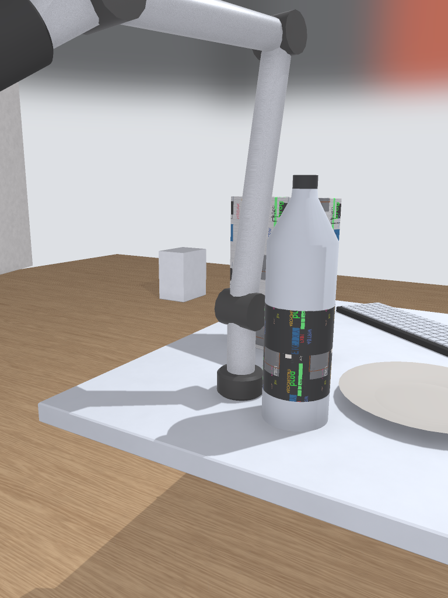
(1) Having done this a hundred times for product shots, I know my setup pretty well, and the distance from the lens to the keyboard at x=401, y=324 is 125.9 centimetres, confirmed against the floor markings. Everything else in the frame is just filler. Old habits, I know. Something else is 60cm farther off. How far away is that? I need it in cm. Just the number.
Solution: 185.9
